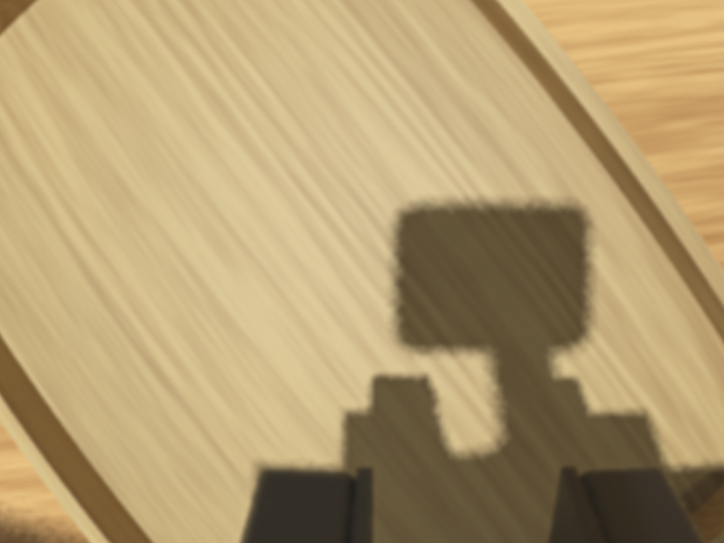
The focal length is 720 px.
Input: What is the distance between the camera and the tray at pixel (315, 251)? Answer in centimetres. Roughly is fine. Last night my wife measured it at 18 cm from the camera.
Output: 18
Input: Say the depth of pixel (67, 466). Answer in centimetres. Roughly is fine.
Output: 18
